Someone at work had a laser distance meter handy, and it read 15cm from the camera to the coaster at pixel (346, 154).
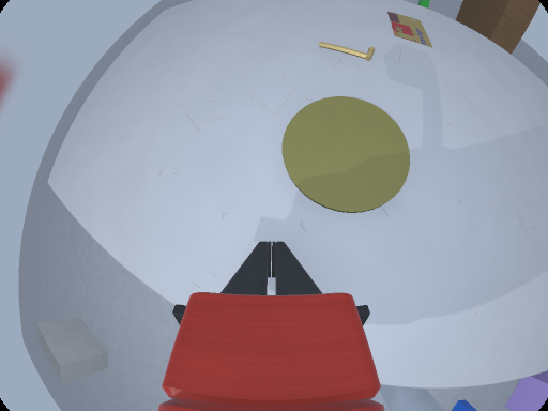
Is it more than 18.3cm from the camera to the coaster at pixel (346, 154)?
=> no
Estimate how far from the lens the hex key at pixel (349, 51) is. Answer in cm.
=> about 17.6cm
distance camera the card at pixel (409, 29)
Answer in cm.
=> about 17.9cm
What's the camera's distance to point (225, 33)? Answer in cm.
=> about 23.4cm
